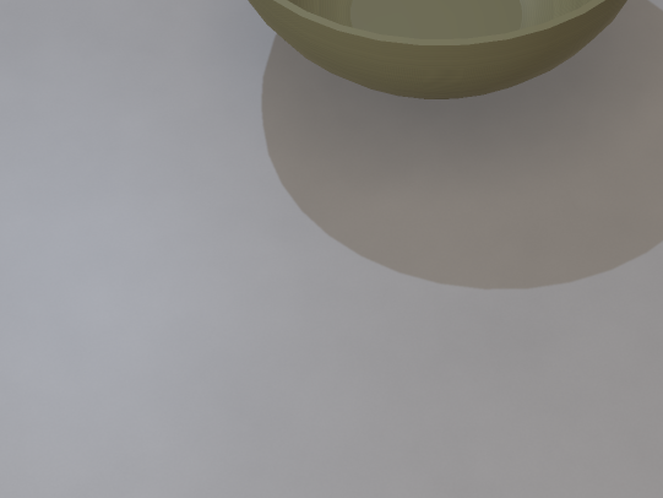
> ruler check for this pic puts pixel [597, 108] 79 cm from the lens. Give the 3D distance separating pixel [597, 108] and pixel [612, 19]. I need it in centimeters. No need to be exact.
5
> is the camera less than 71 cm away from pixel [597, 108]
No
